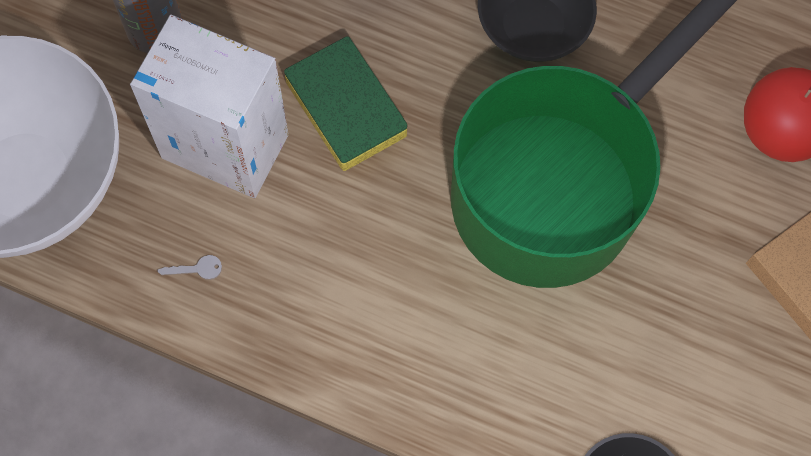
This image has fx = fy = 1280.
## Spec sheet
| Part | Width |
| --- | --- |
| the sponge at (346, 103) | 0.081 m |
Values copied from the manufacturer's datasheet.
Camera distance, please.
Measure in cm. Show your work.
Actual span = 8.1 cm (as stated)
Edge pixels: (312, 124), (378, 81)
Apparent span = √((378 − 312)² + (124 − 81)²) = 79 px
Distance = focal length × actual span / apparent span = 1280 × 8.1 / 79 = 131.2 cm
